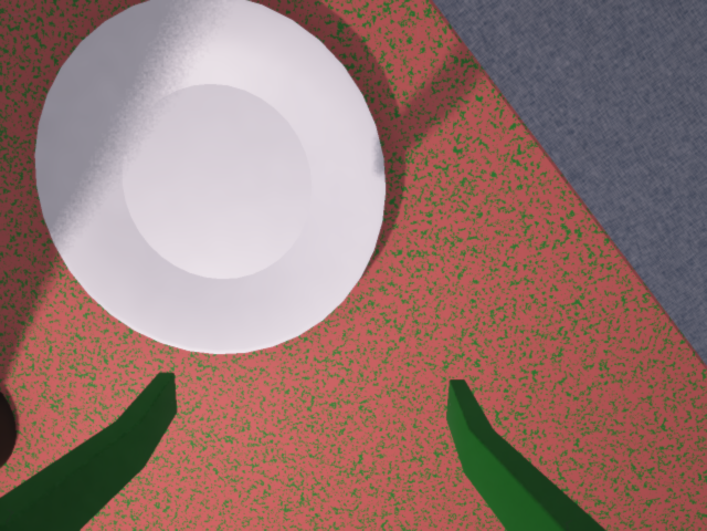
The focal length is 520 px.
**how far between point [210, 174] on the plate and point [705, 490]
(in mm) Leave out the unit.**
361

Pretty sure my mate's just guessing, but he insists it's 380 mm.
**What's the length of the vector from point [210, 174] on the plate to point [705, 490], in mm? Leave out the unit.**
361

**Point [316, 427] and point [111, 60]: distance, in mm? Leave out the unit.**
245

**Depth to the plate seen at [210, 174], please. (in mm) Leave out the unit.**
296

